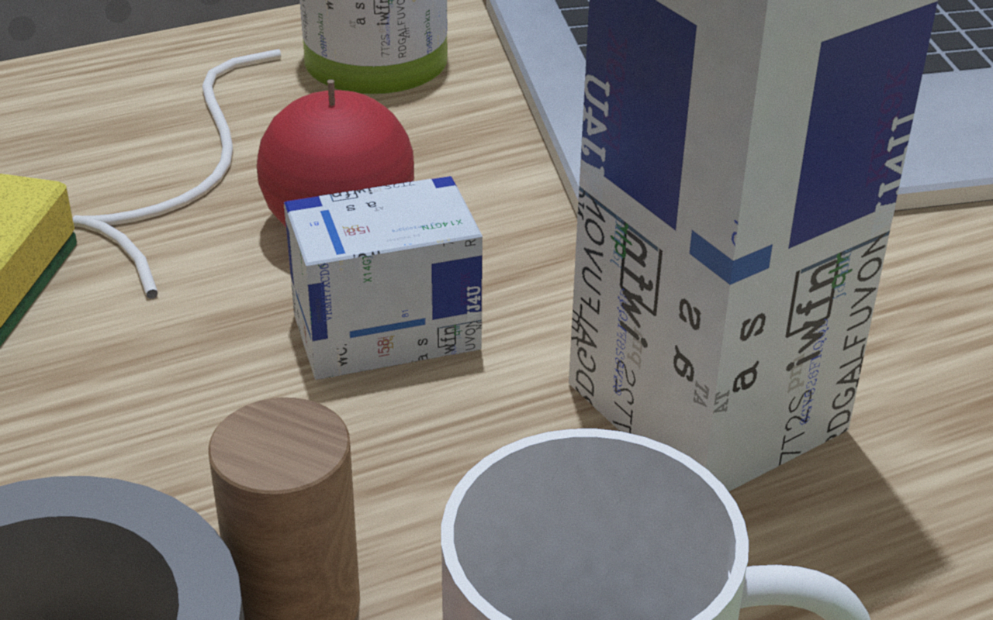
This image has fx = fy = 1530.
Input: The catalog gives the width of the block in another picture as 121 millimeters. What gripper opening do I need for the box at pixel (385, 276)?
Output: 72 millimeters
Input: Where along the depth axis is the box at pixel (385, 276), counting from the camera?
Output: 538 millimeters
